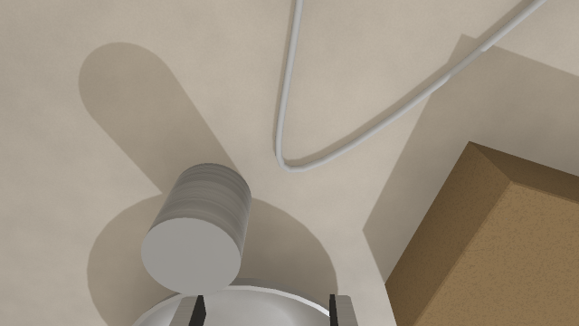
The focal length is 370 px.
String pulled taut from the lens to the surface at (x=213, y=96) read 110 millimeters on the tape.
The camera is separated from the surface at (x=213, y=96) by 110 millimeters.
